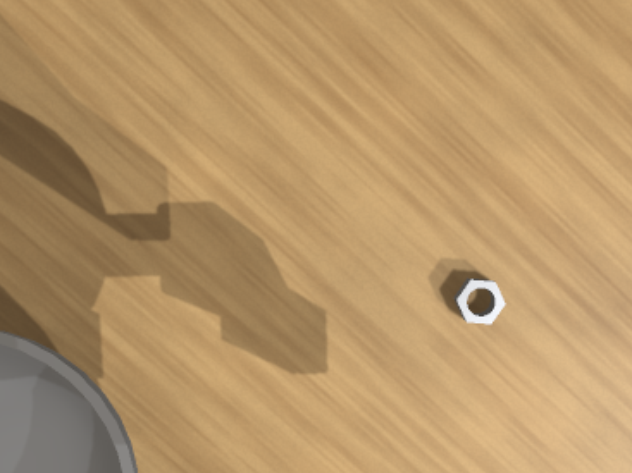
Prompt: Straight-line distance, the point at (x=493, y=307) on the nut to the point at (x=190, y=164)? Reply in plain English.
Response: Looks like 10 centimetres.

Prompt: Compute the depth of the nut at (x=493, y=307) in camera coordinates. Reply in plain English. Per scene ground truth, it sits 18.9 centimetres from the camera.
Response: 18.9 centimetres.

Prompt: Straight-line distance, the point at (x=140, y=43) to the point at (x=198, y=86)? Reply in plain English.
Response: 2.1 centimetres

